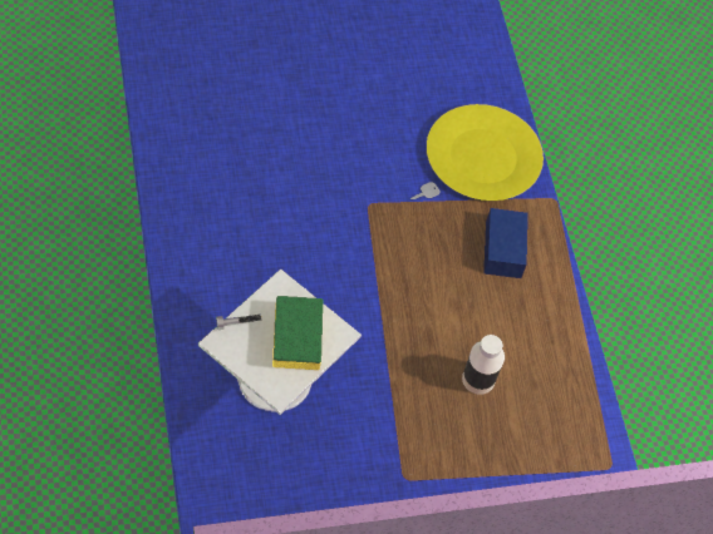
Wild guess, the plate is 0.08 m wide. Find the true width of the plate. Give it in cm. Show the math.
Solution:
Distance: about 244.6 cm
Opposite edges: (427, 152), (541, 152)
Size in the image = 541 - 427 = 114 px
Focal length: about 1560 px
Actual size = distance * size in the image / focal length = 244.6 * 114 / 1560 = 17.9 cm
